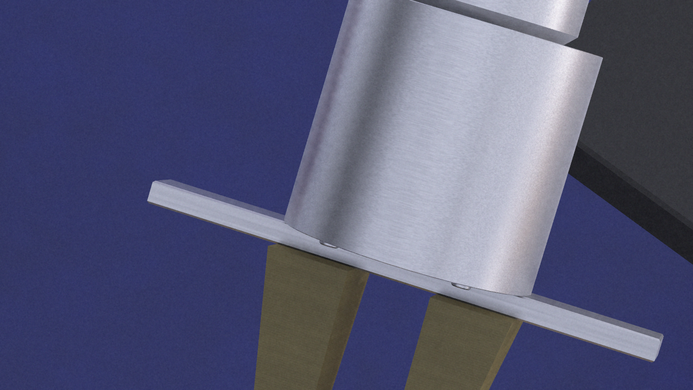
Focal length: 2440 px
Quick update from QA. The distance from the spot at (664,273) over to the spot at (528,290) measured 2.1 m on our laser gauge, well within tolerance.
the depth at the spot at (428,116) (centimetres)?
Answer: About 76.9 cm
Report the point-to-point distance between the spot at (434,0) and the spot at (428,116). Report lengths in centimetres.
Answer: About 4 cm
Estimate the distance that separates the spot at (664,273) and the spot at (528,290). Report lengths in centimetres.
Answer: 210 cm
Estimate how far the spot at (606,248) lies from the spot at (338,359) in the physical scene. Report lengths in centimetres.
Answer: About 208.1 cm
